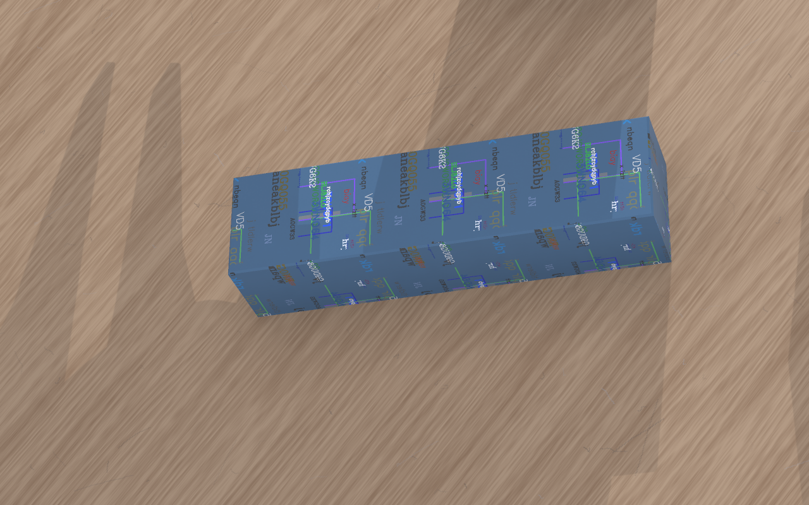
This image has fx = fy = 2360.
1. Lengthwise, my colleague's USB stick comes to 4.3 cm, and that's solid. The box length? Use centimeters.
18.1
